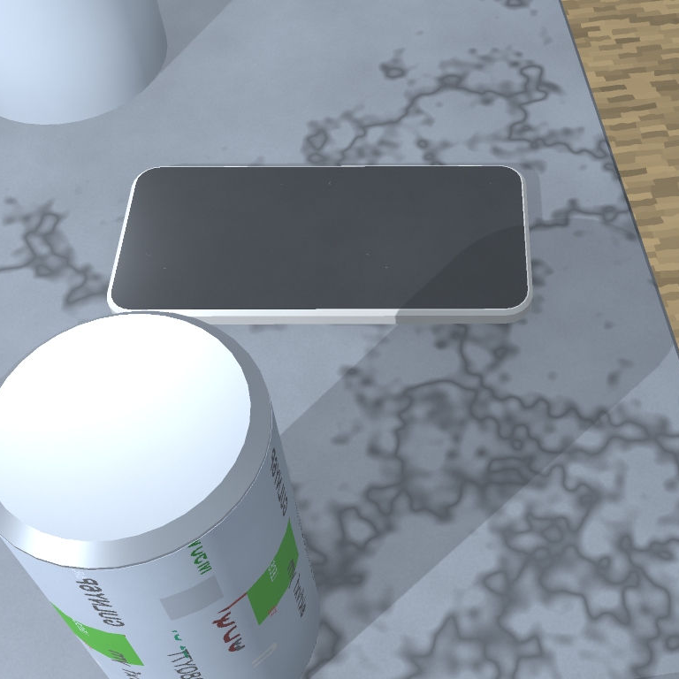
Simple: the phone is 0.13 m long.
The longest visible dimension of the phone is 0.13 m.
